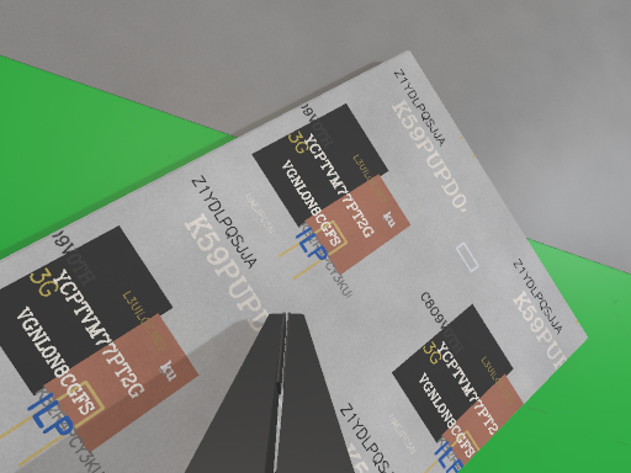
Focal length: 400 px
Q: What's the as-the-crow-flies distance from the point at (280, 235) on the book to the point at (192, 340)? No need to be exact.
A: Around 4 cm.
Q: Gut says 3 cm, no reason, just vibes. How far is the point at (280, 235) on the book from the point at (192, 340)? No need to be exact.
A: Around 4 cm.
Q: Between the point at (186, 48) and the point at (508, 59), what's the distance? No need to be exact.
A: Around 15 cm.
